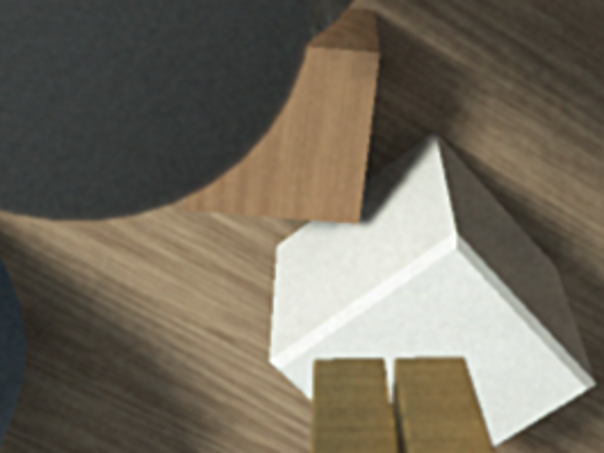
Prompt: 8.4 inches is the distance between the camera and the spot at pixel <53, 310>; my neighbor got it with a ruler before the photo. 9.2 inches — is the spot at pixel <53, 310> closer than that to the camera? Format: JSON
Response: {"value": true}

